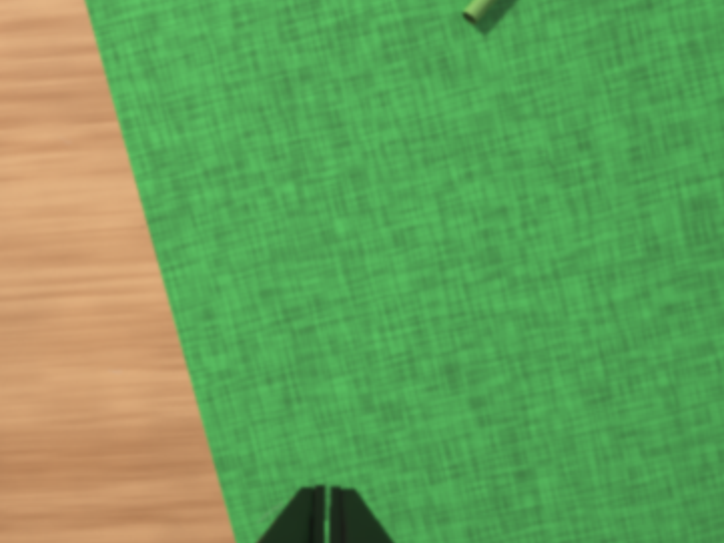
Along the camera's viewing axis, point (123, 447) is 20.1 cm out.
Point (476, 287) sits 19.7 cm from the camera.
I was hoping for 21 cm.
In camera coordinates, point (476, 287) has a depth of 19.7 cm.
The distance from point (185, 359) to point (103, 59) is 11.7 cm.
